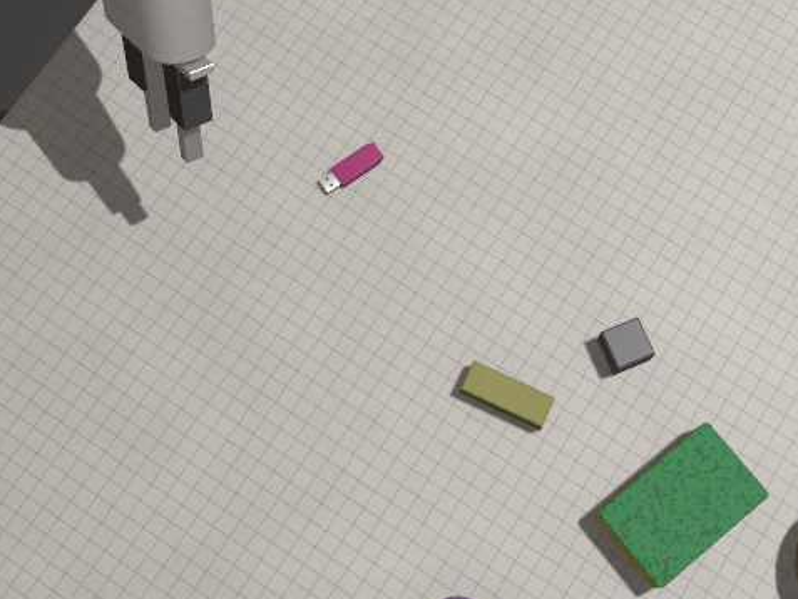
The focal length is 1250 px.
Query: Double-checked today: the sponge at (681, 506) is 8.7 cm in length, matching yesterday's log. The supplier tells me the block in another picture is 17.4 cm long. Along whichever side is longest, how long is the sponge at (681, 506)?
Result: 8.7 cm.
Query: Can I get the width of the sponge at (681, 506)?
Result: 5.4 cm.
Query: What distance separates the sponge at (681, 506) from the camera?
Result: 72.2 cm.
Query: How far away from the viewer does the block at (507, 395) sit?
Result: 75.2 cm.
